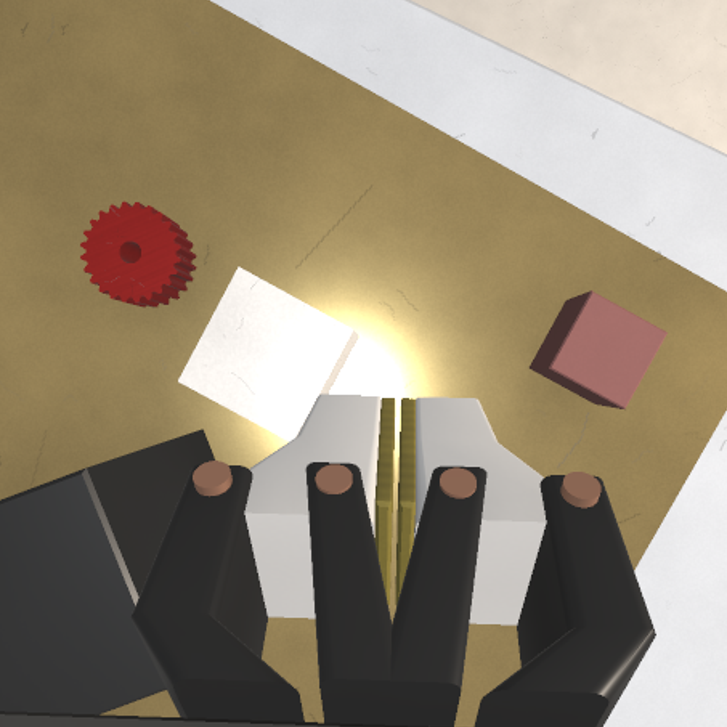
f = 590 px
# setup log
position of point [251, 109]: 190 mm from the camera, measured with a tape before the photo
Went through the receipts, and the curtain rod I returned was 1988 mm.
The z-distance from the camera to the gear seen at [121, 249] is 178 mm.
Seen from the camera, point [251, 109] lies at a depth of 190 mm.
